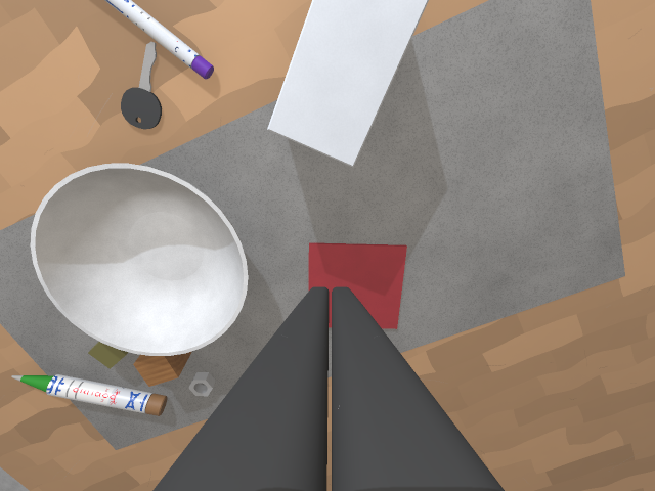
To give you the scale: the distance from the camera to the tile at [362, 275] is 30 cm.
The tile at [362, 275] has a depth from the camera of 30 cm.
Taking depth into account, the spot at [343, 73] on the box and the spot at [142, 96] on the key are 15.4 cm apart.
